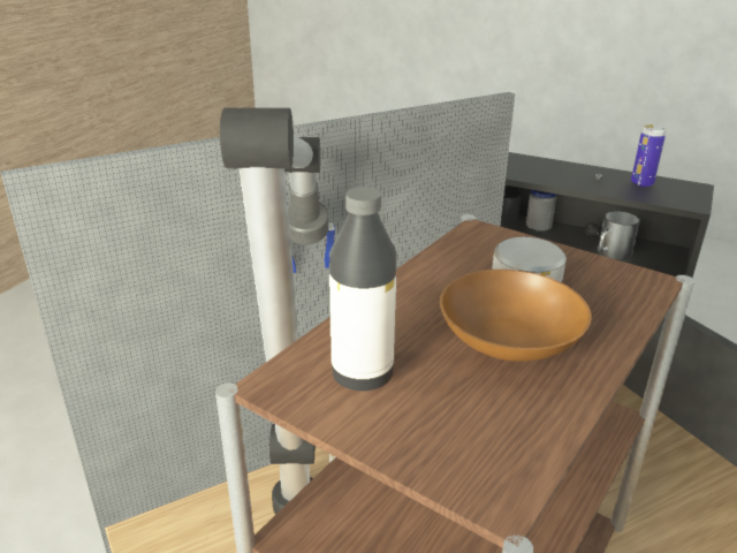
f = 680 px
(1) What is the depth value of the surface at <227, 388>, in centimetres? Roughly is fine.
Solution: 65 cm
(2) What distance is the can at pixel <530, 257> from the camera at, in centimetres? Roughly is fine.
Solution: 81 cm
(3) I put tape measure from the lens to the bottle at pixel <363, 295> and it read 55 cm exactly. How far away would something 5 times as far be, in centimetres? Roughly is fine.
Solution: 275 cm
